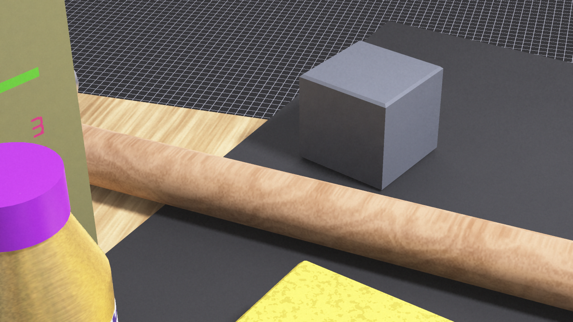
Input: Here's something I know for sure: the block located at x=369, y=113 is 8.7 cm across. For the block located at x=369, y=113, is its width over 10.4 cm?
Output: No.
